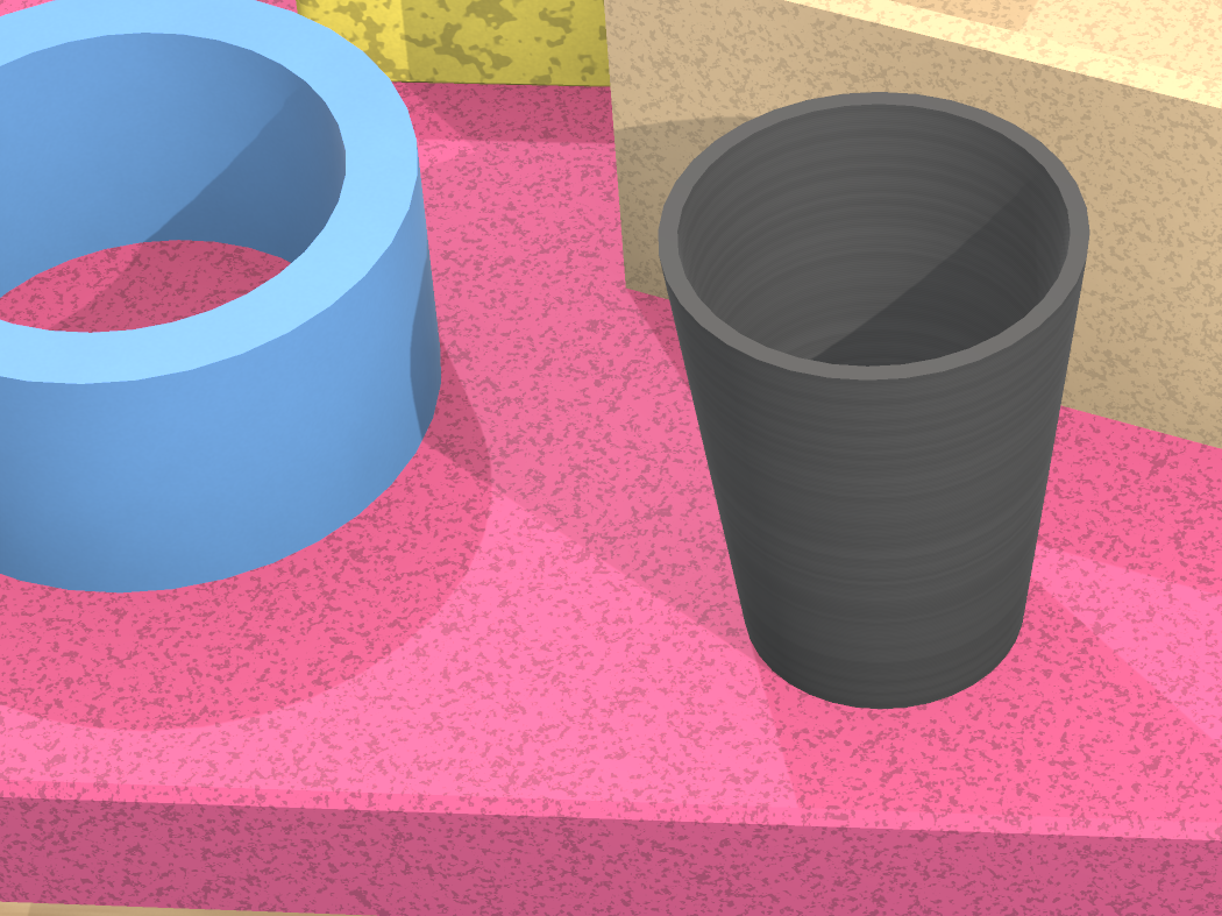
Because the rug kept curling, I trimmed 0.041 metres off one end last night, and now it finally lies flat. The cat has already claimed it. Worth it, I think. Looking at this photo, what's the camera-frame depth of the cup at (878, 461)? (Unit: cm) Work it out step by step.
Real span ≈ 5.9 cm
Opposite edges: (685, 365), (1055, 430)
Apparent span = √((1055 - 685)² + (430 - 365)²) = 376 px
Focal length ≈ 4910 px
Distance = focal length × real span / apparent span = 4910 × 5.9 / 376 = 77.0 cm
